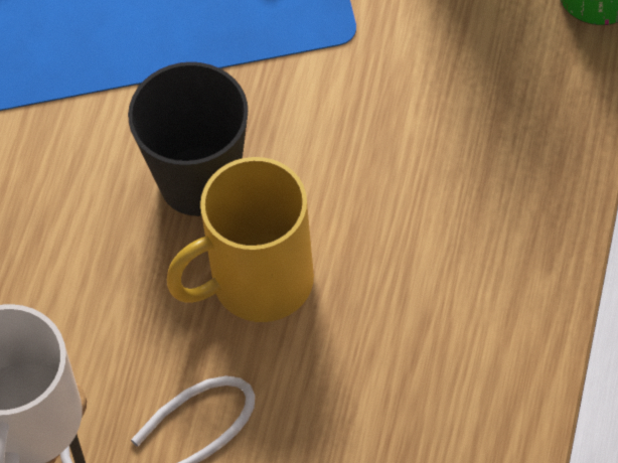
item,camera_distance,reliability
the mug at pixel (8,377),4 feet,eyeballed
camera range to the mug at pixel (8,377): 5 feet
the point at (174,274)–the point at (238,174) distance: 0.3 feet
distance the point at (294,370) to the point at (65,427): 1.1 feet
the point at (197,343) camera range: 5.9 feet
